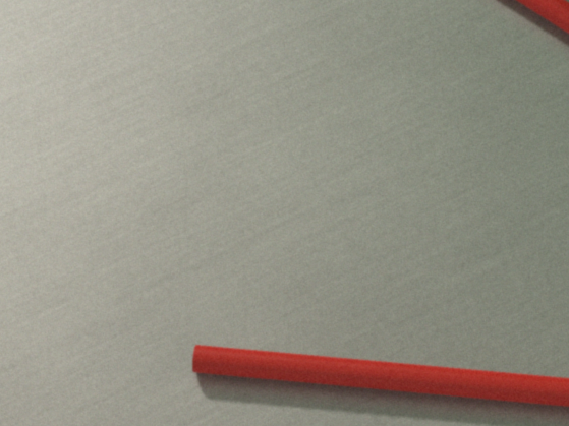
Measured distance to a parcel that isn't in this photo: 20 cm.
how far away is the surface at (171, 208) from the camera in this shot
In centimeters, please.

The surface at (171, 208) sits about 42.7 cm away.

